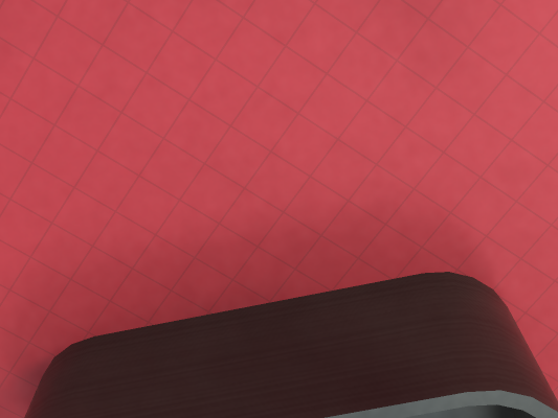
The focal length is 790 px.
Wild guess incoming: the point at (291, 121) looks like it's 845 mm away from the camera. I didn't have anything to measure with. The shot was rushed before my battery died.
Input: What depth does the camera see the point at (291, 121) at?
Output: 161 mm
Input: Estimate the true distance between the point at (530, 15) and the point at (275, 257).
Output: 72 mm
